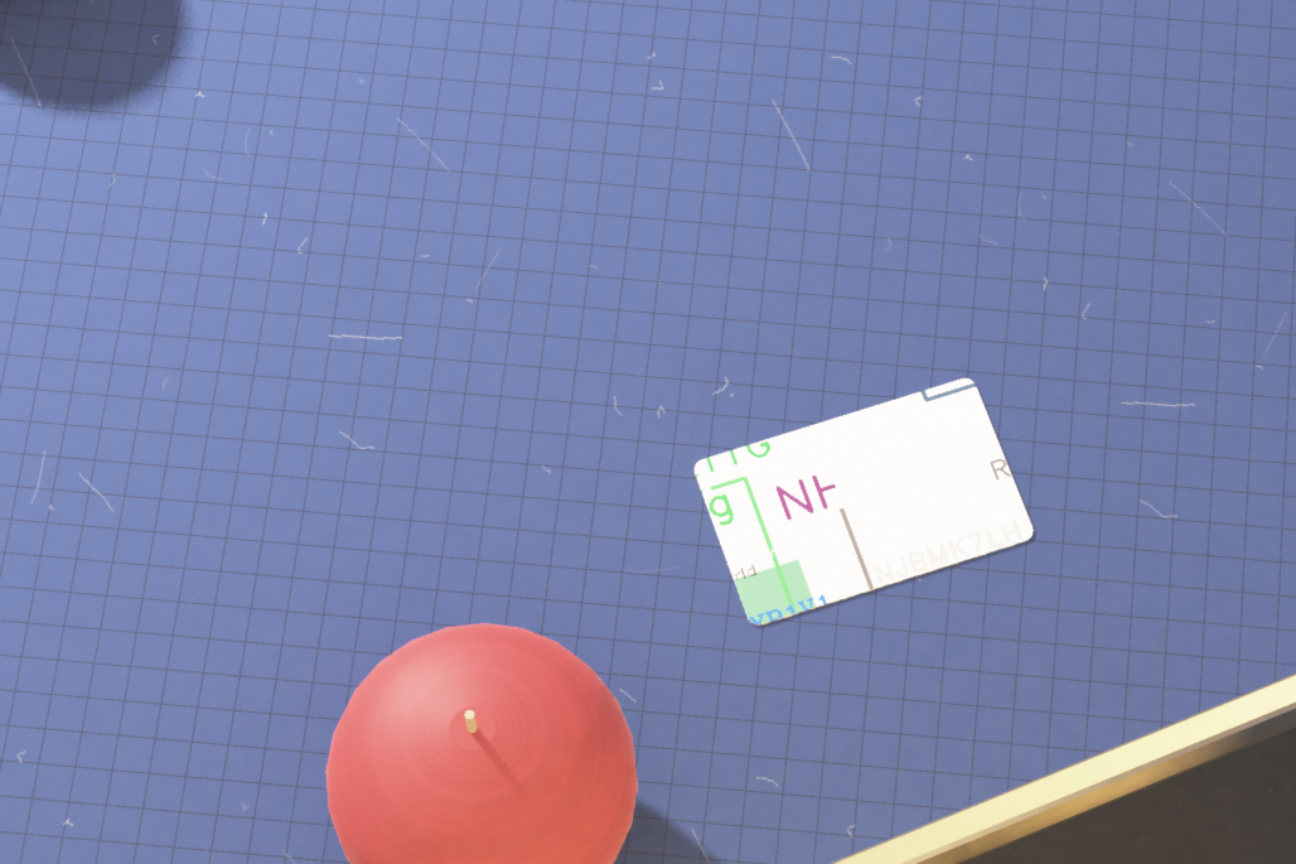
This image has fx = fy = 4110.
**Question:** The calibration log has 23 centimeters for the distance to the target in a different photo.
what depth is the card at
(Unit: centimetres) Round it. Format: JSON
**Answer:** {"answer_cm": 118}

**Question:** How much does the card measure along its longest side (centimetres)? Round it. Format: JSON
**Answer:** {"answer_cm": 9}

